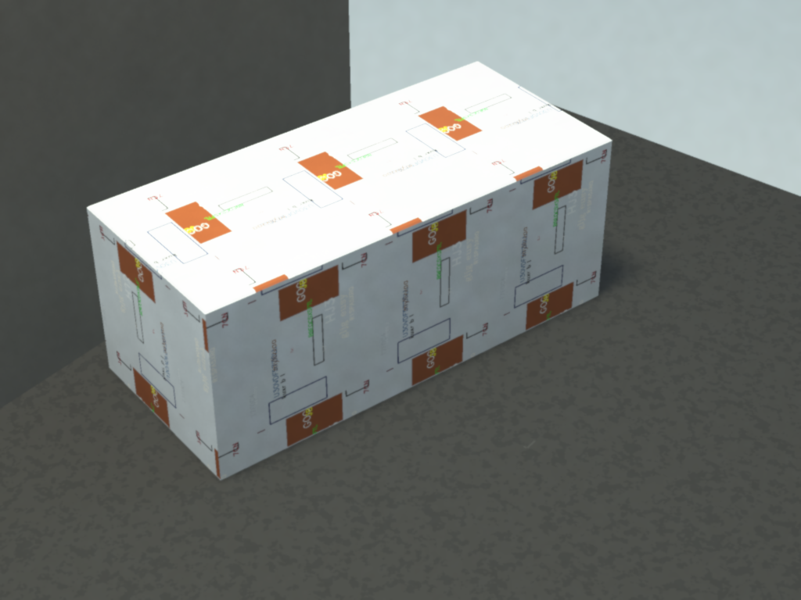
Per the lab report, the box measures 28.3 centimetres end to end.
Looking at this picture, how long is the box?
28.3 centimetres end to end.

